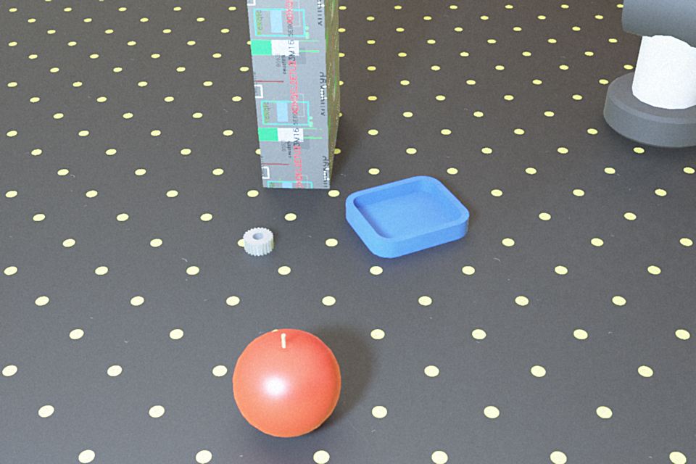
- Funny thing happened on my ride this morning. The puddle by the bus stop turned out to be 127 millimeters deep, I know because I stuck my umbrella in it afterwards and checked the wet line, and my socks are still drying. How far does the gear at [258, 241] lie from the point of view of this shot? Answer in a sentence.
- The range from the camera to the gear at [258, 241] is 731 millimeters.
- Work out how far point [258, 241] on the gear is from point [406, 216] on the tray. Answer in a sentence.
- The vector from point [258, 241] on the gear to point [406, 216] on the tray has a length of 141 millimeters.
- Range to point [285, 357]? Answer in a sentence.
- The camera depth at point [285, 357] is 541 millimeters.
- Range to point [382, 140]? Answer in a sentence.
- Point [382, 140] has a depth from the camera of 892 millimeters.
